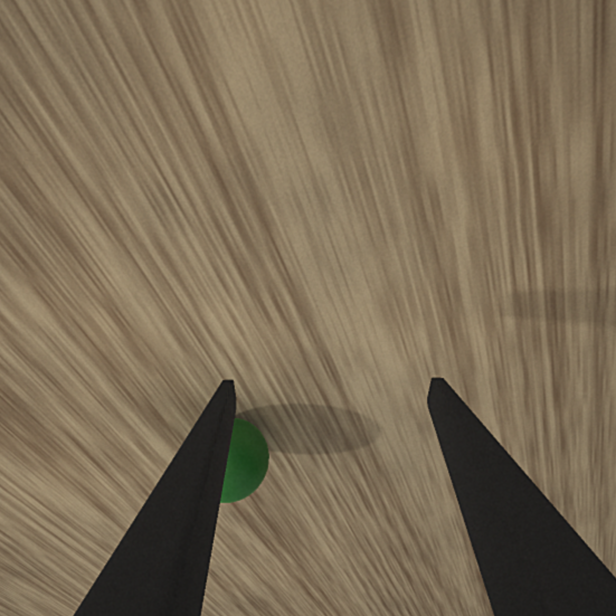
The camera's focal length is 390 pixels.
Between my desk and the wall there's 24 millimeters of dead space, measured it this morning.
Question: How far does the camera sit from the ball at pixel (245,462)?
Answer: Around 155 millimeters.

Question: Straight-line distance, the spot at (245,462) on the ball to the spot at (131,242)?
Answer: The distance is about 94 millimeters.

